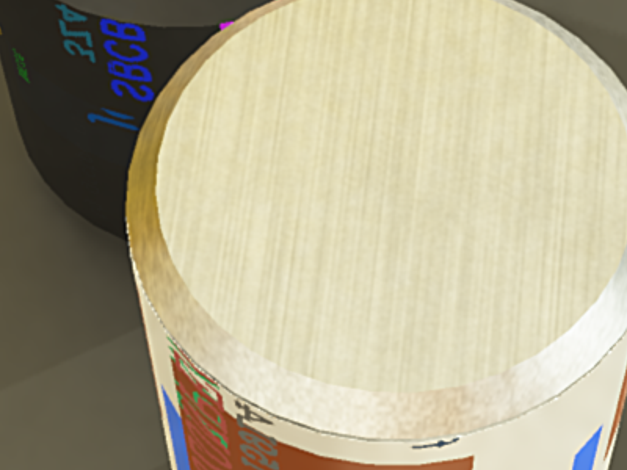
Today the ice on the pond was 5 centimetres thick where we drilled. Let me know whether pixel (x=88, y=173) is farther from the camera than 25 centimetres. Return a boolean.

true

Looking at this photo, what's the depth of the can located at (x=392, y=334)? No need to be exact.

25 centimetres

